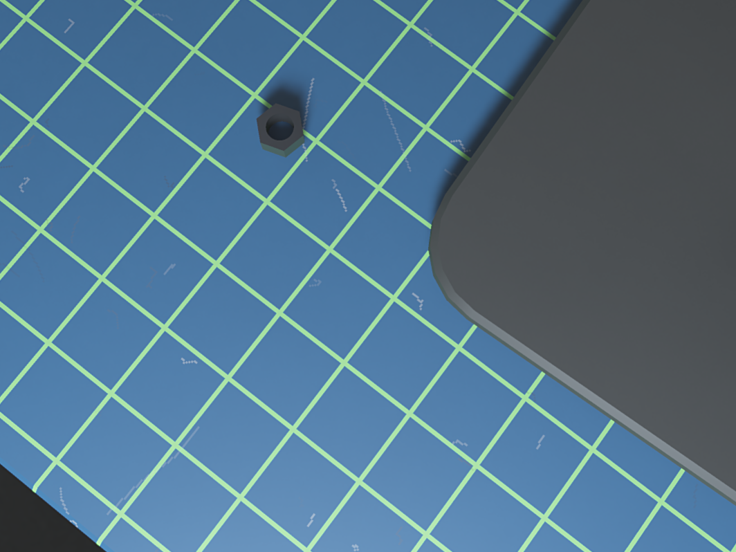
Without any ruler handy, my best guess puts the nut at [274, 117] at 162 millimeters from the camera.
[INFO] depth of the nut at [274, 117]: 235 millimeters
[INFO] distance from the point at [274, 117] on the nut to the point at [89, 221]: 62 millimeters
